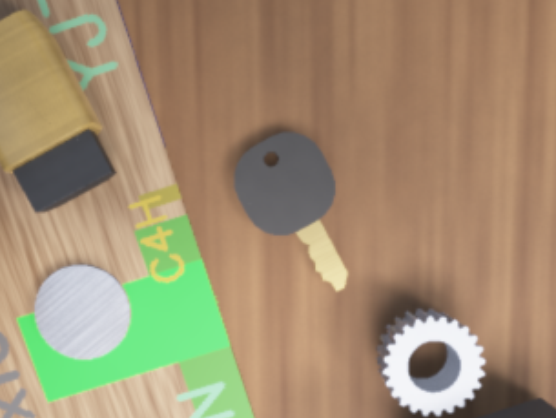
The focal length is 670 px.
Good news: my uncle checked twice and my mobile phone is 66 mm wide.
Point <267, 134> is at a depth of 182 mm.
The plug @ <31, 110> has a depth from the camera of 166 mm.
